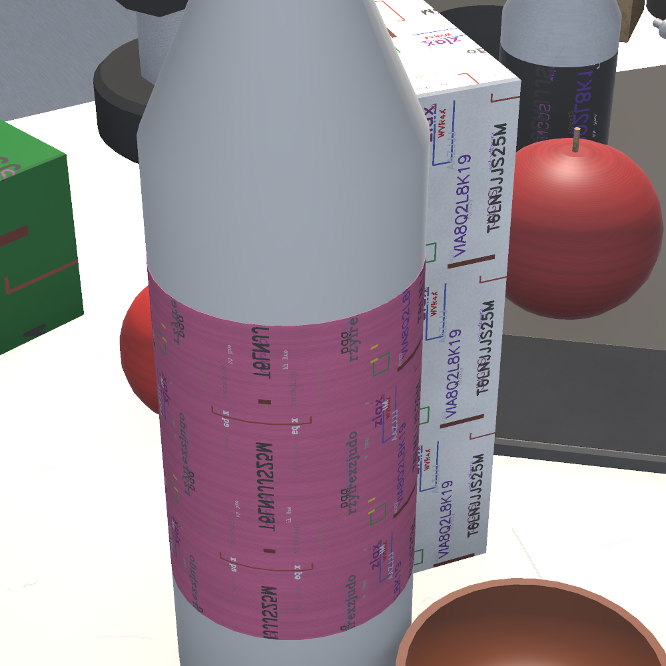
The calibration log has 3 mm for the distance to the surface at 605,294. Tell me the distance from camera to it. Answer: It looks closer to 616 mm, so I'd double-check that 3 mm.
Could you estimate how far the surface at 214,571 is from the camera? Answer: 432 mm
